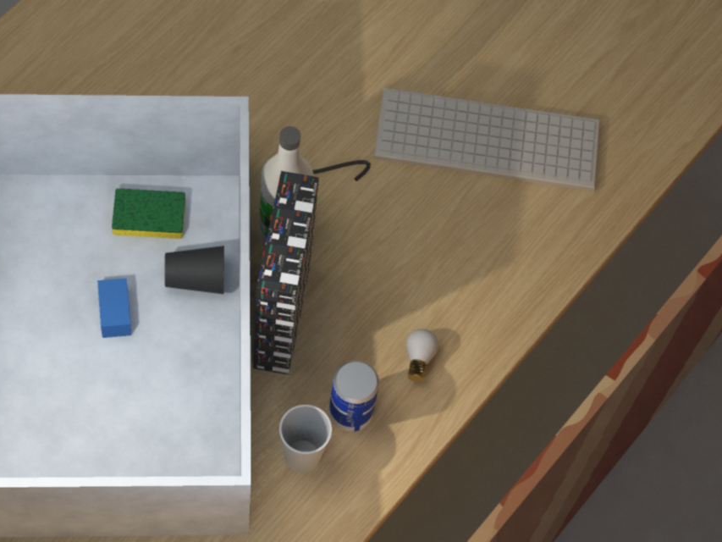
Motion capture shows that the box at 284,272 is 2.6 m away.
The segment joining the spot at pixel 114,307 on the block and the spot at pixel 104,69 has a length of 0.51 m.
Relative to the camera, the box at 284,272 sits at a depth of 2.6 m.
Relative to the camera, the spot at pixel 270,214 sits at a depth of 2.85 m.
